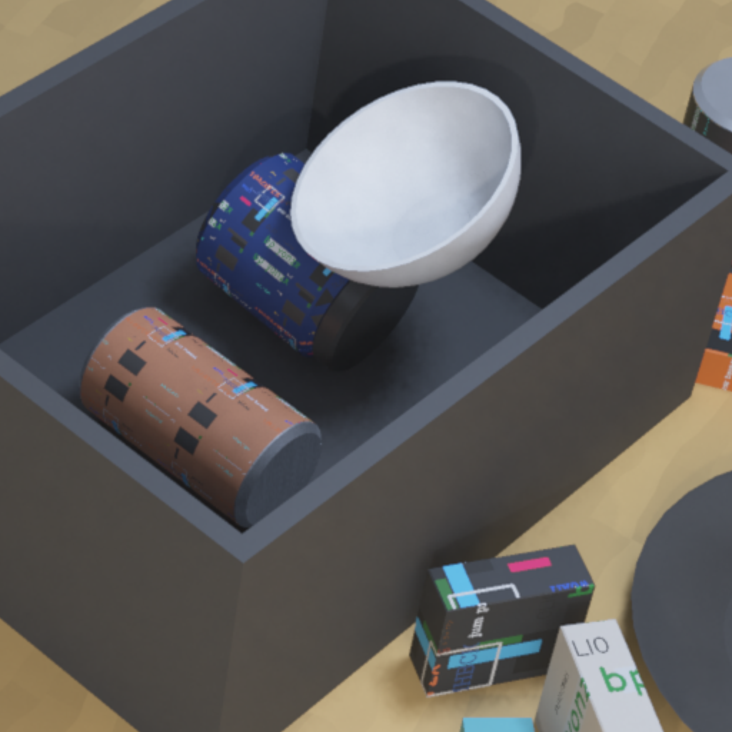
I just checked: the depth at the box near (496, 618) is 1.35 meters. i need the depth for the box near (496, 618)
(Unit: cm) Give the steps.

Depth = 135.0 cm (given)
There's nothing to calculate: the depth is 135.0 cm.
